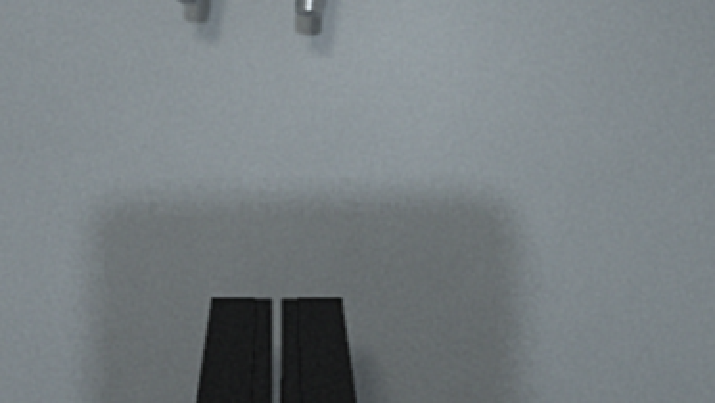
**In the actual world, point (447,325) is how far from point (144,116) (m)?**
0.061 m

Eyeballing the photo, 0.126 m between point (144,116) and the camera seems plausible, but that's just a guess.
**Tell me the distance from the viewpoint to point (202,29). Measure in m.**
0.122 m

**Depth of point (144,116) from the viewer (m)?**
0.122 m

